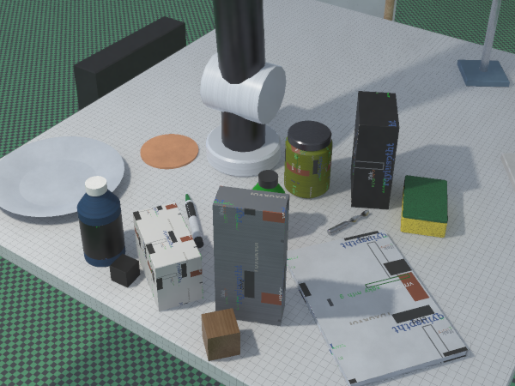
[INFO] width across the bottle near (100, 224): 0.06 m
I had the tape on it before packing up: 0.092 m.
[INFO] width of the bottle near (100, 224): 0.092 m
